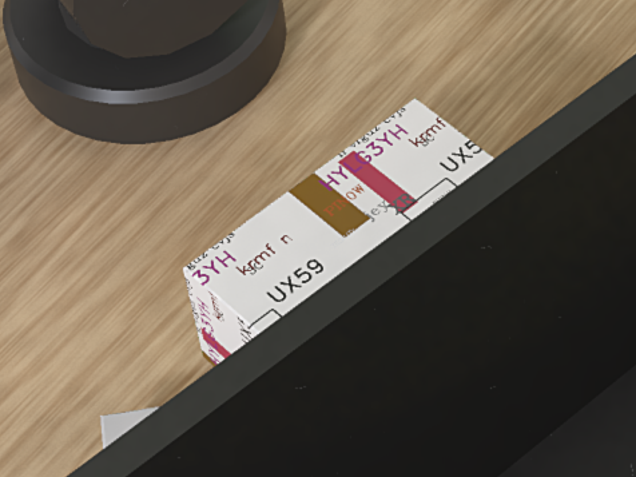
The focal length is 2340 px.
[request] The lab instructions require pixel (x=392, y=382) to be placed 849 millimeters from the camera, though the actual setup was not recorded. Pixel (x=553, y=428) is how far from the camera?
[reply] ~933 millimeters
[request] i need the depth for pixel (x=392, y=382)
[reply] ~822 millimeters
